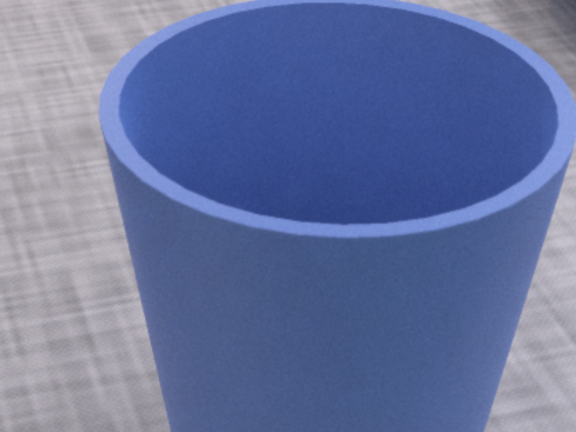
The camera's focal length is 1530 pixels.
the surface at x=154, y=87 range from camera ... 0.25 m
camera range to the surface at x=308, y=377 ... 0.224 m
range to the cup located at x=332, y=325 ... 0.216 m
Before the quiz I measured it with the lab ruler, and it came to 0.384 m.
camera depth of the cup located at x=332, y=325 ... 0.384 m
